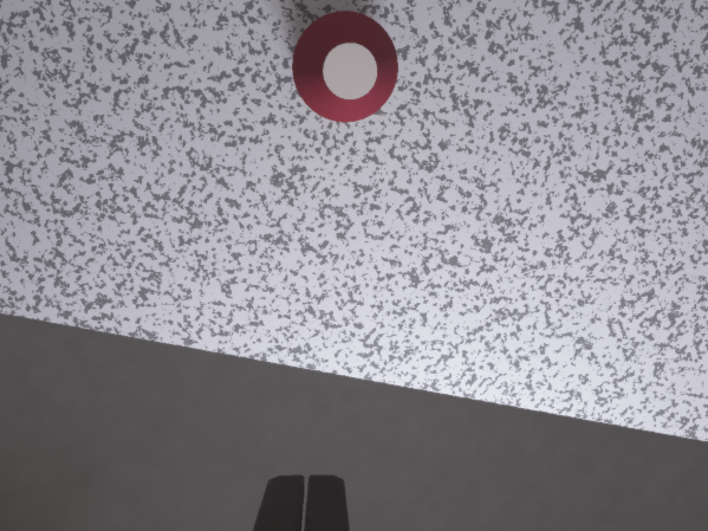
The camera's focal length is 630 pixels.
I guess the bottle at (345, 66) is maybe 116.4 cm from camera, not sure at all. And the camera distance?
35.1 cm
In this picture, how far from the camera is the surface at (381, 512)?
177.7 cm
